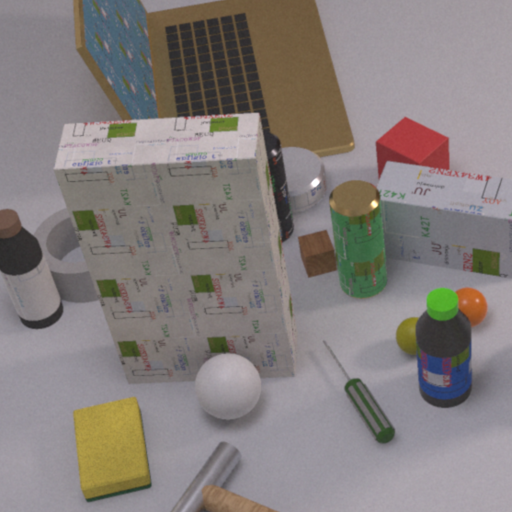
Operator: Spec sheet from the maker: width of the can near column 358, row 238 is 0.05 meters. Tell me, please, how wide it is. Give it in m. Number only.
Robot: 0.05
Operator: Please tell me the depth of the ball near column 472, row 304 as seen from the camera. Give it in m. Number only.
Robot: 1.26
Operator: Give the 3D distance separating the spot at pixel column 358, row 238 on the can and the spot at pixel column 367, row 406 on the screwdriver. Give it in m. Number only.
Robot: 0.17
